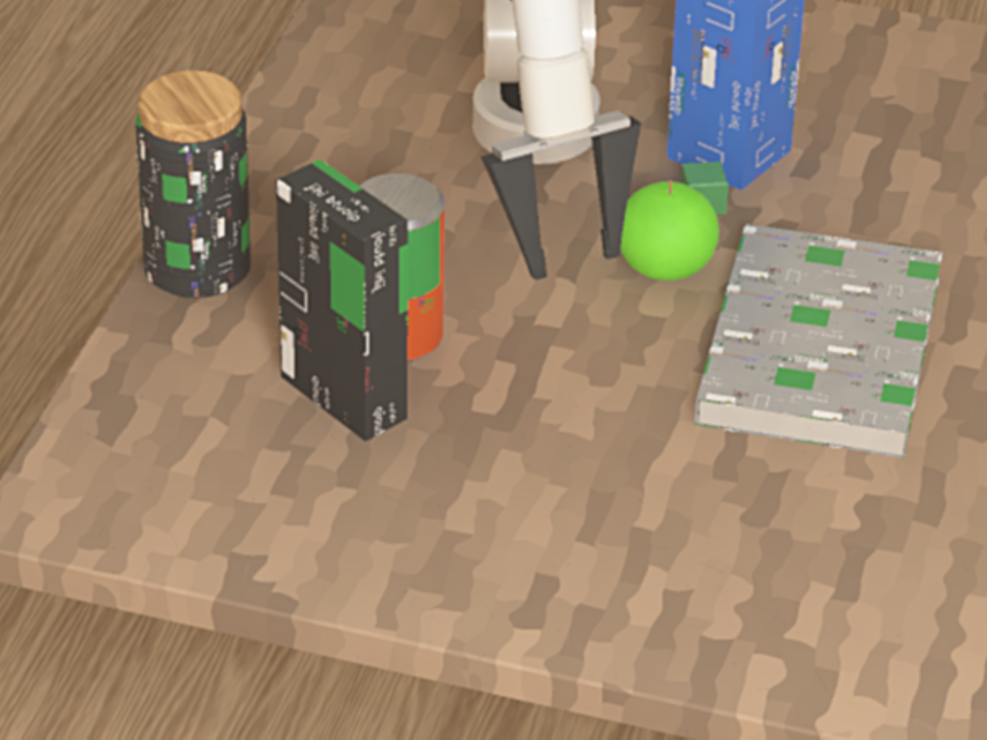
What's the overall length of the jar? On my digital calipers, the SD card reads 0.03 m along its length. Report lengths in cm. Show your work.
Depth ≈ 231.9 cm
Opposite edges: (188, 71), (198, 297)
Span in pixels = √((198 - 188)² + (297 - 71)²) = 226 px
Focal length ≈ 3250 px
True span = depth × span in pixels / focal length = 231.9 × 226 / 3250 = 16.1 cm
